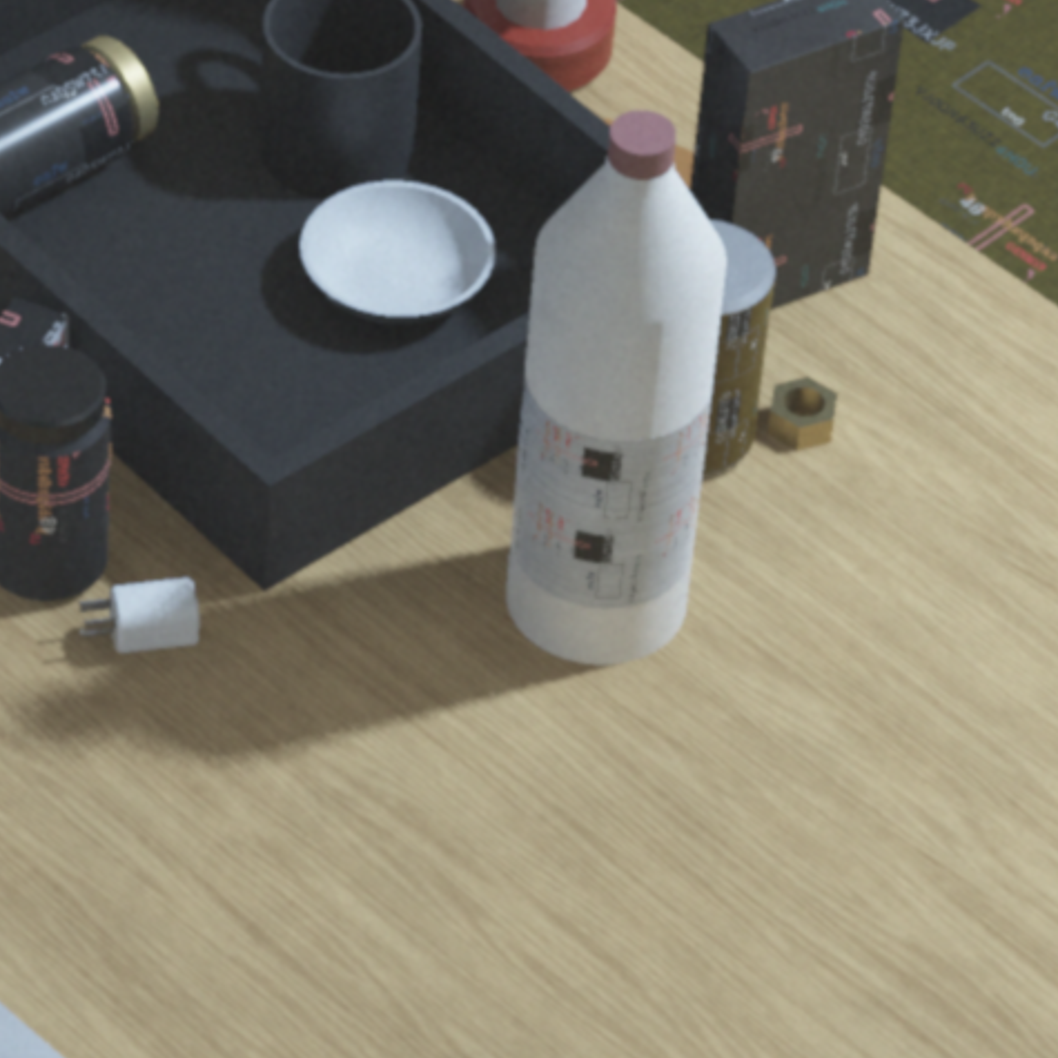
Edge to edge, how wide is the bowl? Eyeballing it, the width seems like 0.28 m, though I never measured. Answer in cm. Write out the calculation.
Distance from the camera ≈ 316.6 cm
Edge pixels: (301, 253), (493, 253)
Size in pixels = 493 - 301 = 192 px
Focal length ≈ 6170 px
True size = distance from the camera * size in pixels / focal length = 316.6 * 192 / 6170 = 9.9 cm
